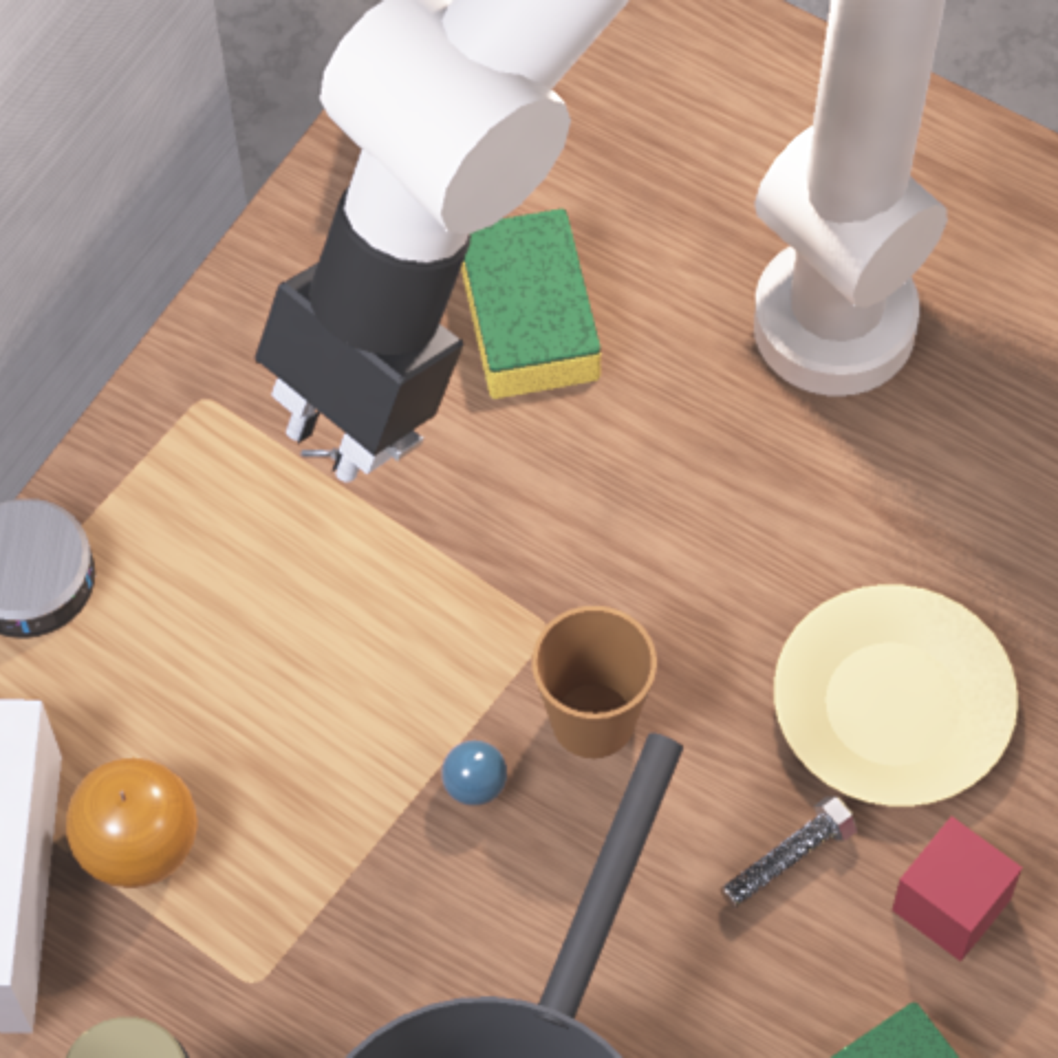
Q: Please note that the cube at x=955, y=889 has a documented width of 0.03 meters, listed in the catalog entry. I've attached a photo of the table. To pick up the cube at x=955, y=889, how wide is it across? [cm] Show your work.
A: Actual size: about 3.0 cm, as given
There's nothing to calculate: the width is 3.0 cm.
